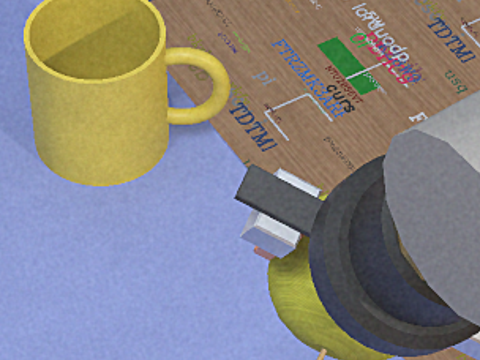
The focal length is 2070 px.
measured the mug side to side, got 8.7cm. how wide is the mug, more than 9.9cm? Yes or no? No
